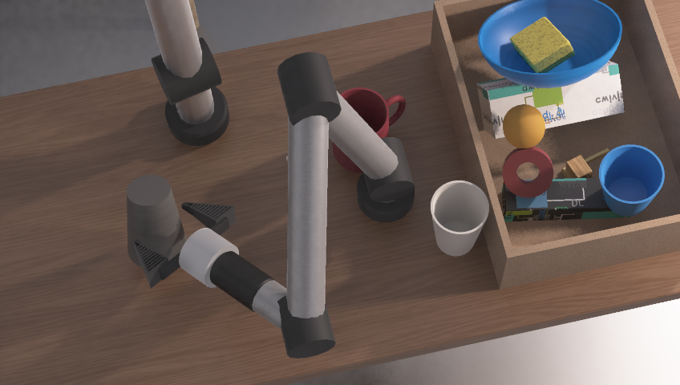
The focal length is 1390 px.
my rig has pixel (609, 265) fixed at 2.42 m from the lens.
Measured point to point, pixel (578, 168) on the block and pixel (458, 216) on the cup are 0.23 m apart.
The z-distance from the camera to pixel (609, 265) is 2.42 m.
